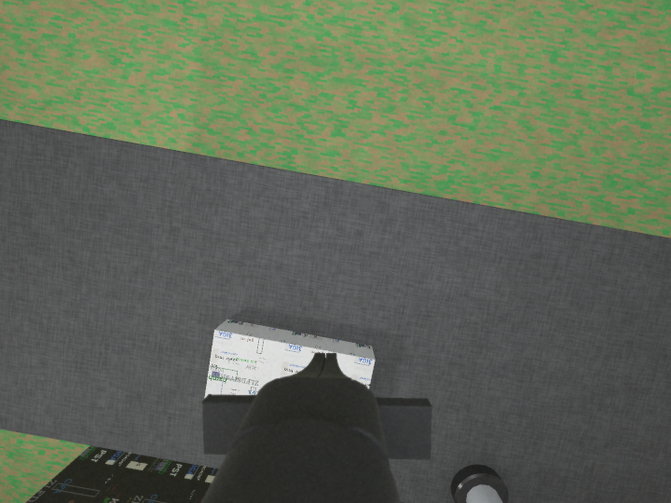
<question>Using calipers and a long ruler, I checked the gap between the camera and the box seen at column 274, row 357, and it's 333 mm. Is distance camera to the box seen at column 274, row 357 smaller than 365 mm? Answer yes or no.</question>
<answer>Yes.</answer>
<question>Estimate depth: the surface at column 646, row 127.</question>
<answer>797 mm.</answer>
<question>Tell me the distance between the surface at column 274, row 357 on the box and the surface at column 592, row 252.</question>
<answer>425 mm.</answer>
